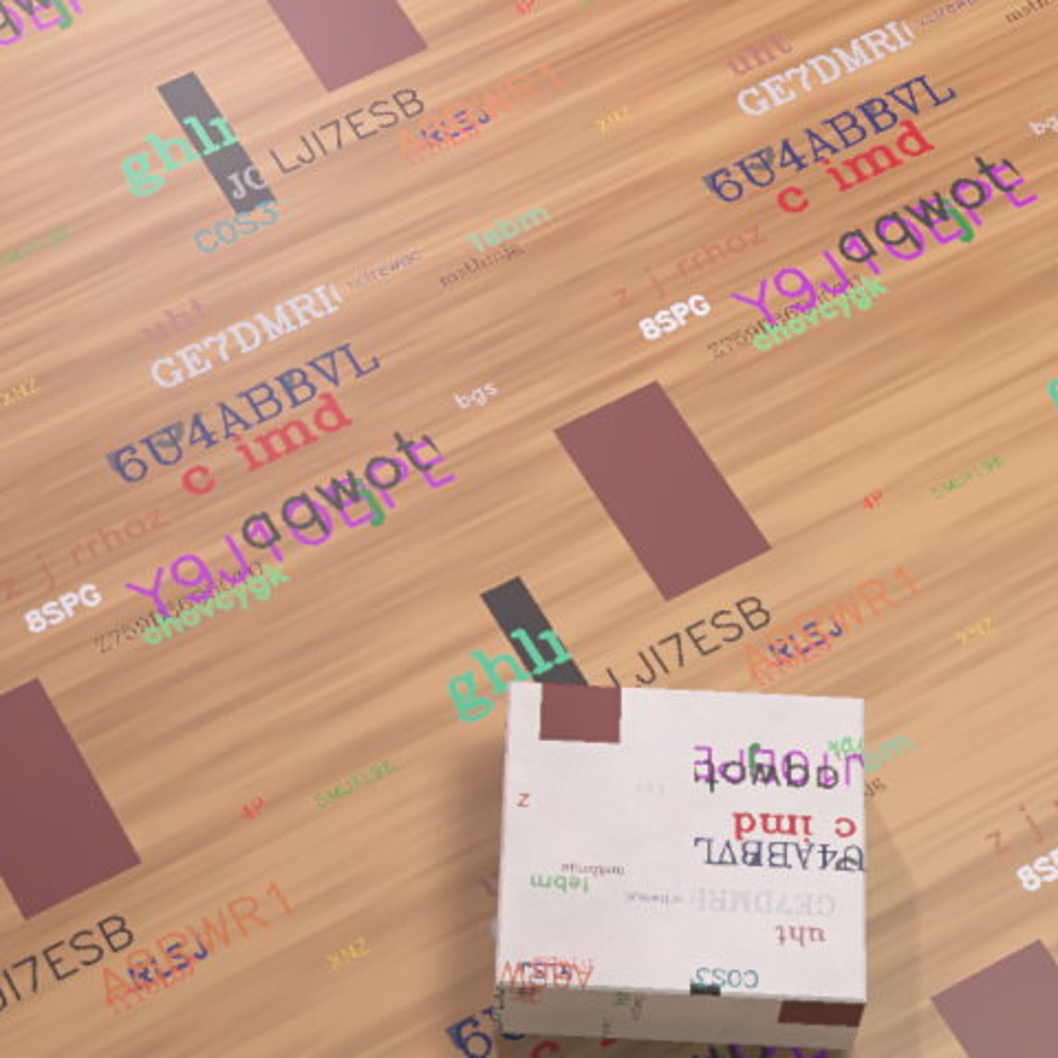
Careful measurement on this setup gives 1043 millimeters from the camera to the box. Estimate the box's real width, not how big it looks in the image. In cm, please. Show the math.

Distance = 104.3 cm, as given
Edge pixels: (502, 857), (863, 874)
Size in pixels = sqrt((863 - 502)^2 + (874 - 857)^2) = 361 px
Focal length: about 3640 px
Actual size = distance * size in pixels / focal length = 104.3 * 361 / 3640 = 10.3 cm
